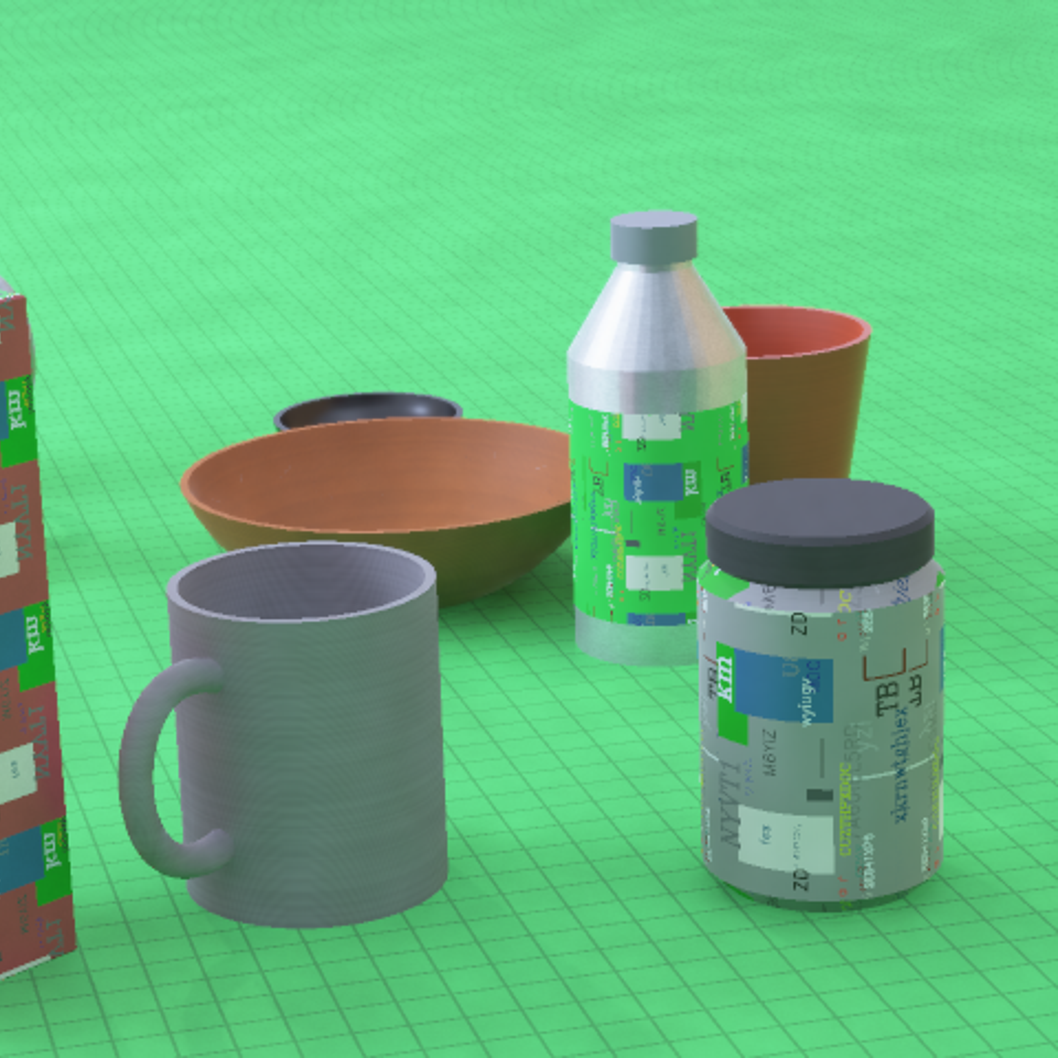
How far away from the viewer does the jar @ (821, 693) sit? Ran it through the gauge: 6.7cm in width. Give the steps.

True size ≈ 6.7 cm, as given
Endpoints: (699, 695), (942, 695)
Size in the image = 942 - 699 = 243 px
Focal length ≈ 3180 px
Depth = focal length · true size / size in the image = 3180 · 6.7 / 243 = 87.7 cm
